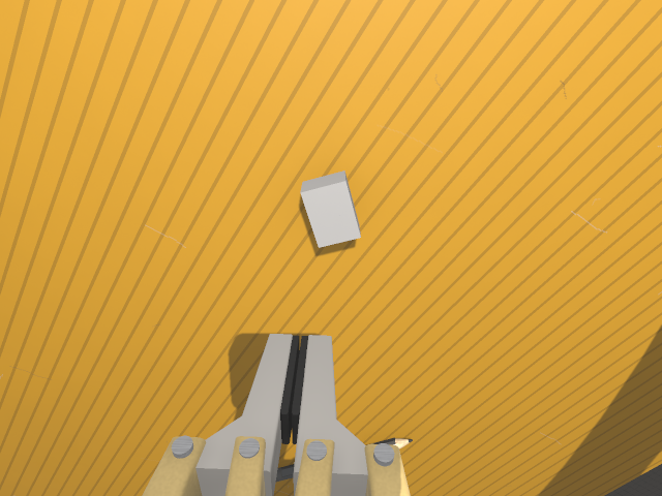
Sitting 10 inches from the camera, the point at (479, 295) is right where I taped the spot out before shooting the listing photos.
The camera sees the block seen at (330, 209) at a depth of 8.1 inches.
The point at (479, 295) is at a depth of 10 inches.
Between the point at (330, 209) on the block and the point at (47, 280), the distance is 7.5 inches.
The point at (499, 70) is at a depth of 7.5 inches.
